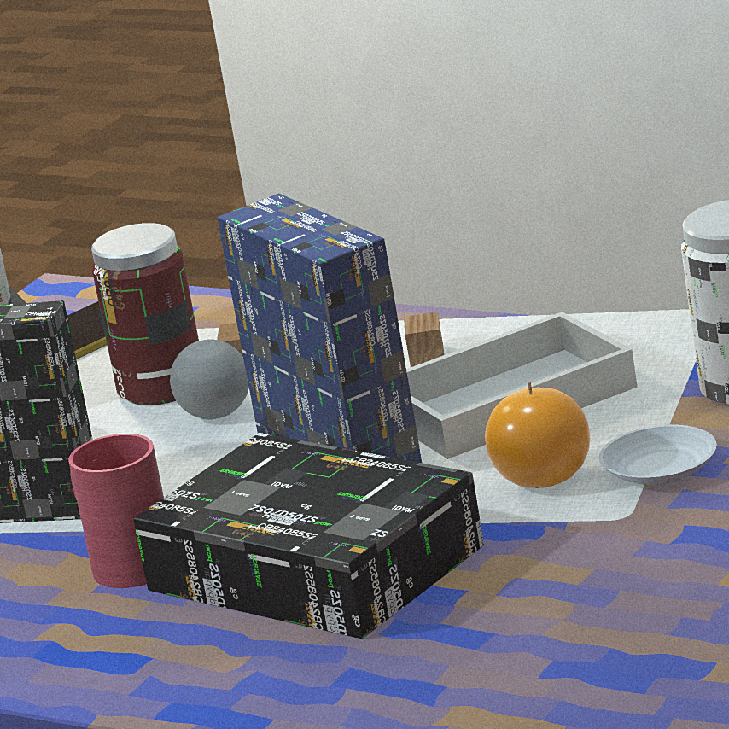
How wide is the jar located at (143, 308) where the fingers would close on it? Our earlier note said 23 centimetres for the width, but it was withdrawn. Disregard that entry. ~8 centimetres
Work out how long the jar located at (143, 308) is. ~15 centimetres
